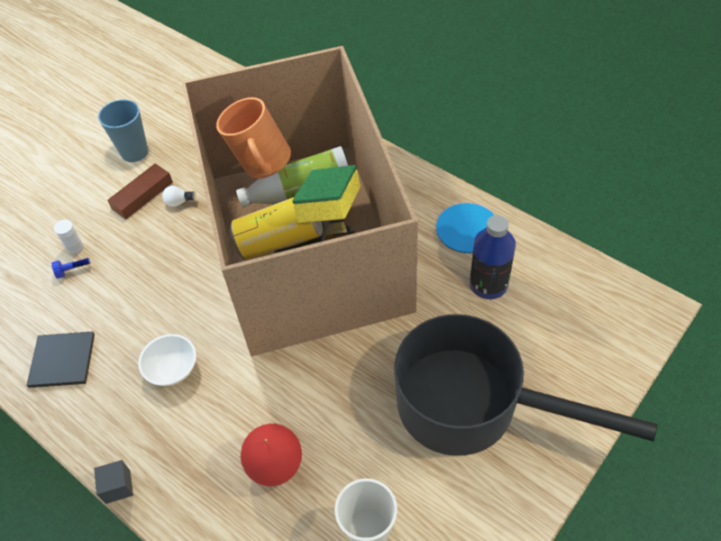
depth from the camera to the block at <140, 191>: 51.5 inches
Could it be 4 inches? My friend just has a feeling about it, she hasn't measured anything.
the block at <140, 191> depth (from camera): 51.5 inches
